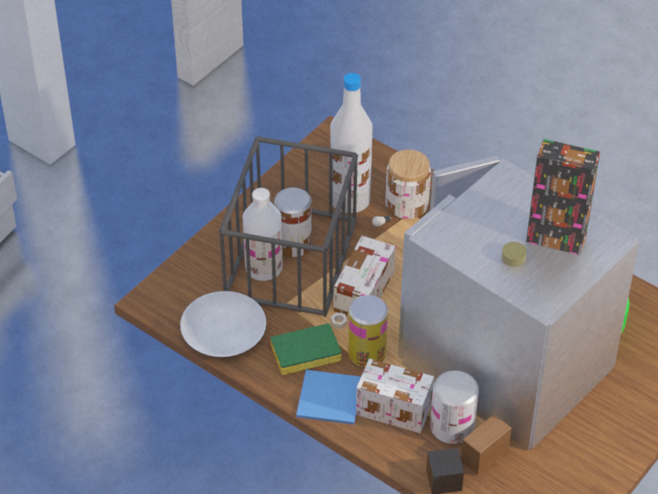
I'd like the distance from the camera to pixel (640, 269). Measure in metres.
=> 4.1 meters
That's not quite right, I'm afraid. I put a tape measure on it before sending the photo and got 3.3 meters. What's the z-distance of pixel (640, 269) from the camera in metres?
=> 3.3 meters
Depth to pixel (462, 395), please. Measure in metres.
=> 2.2 meters
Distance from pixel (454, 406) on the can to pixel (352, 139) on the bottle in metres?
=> 0.5 meters
